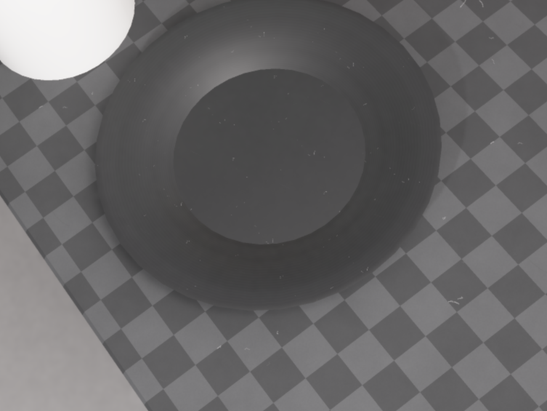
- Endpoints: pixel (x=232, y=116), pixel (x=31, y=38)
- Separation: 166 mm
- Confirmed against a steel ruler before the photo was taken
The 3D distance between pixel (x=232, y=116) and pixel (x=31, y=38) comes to 166 mm.
